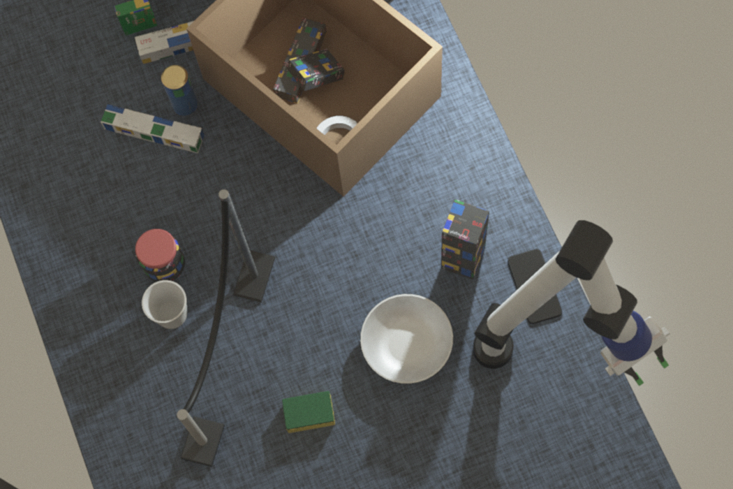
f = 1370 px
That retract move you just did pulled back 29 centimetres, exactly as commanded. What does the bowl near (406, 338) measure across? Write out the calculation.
Depth: about 264.9 cm
Edges: (361, 338), (452, 338)
Size in pixels = 452 - 361 = 91 px
True size = depth * size in pixels / focal length = 264.9 * 91 / 1370 = 17.6 cm
